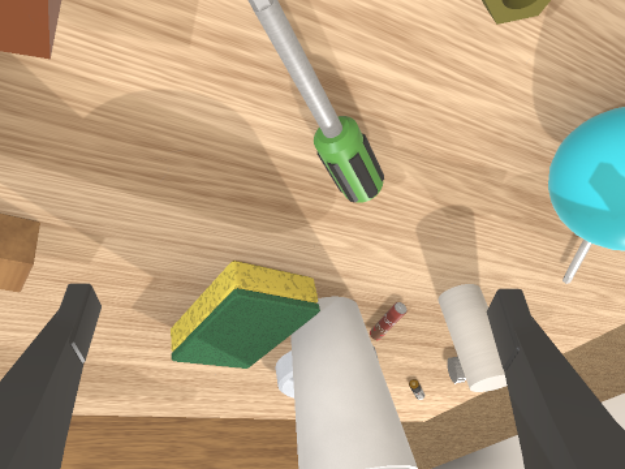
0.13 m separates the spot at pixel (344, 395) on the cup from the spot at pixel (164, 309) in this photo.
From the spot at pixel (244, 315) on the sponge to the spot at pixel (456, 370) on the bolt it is 0.263 m.
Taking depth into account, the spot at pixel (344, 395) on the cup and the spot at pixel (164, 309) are 0.13 m apart.
